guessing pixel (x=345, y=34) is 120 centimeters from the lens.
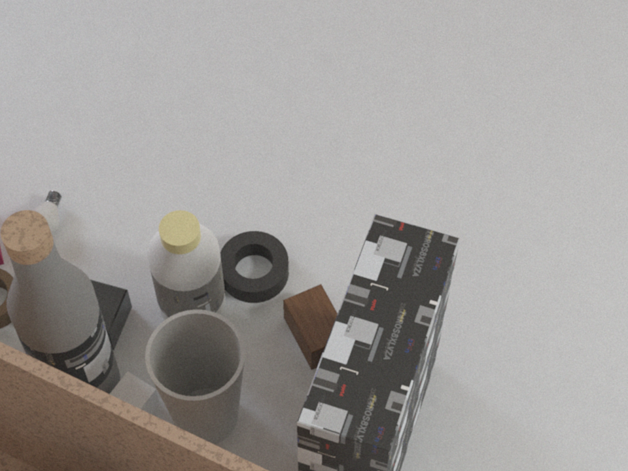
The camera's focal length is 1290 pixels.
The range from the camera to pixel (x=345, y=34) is 117.5 centimeters.
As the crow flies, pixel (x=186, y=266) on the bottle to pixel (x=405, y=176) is 24 centimeters.
